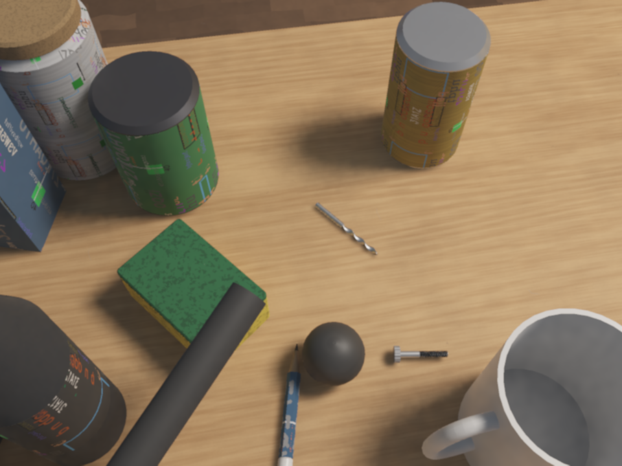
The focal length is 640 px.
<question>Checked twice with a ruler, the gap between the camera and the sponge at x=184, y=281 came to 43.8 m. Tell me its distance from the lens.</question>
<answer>That 43.8 m doesn't fit this picture. I'd estimate 43.8 centimetres.</answer>
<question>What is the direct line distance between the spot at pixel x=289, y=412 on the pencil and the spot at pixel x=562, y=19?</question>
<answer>46 centimetres</answer>
